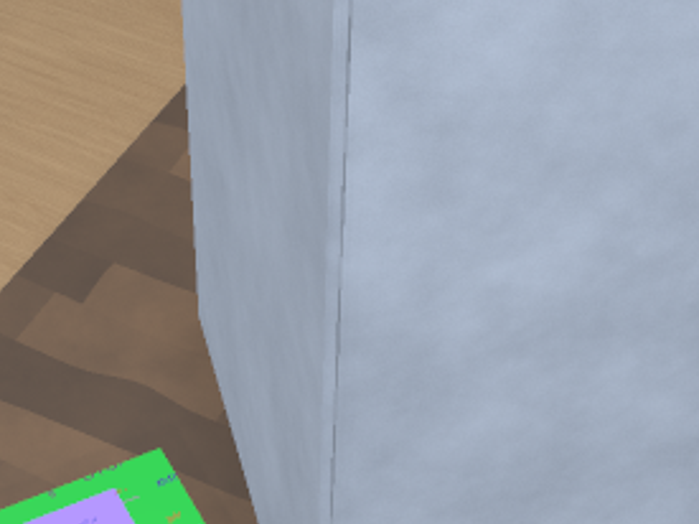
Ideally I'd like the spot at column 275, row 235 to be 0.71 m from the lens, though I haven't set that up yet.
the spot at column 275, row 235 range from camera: 0.73 m.
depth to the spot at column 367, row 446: 0.711 m.
